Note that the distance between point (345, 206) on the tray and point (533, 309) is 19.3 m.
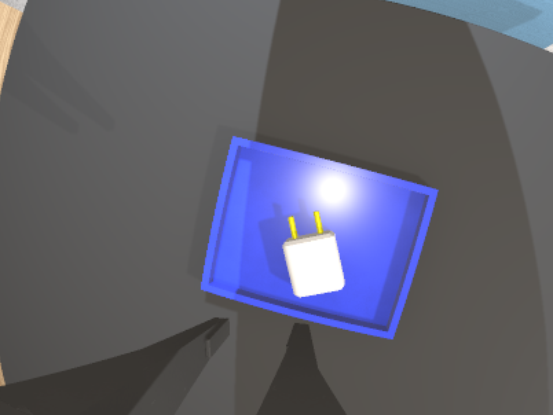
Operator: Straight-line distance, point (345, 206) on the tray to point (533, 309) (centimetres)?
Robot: Roughly 19.3 cm. The 19.3 m figure must have the wrong number or unit.
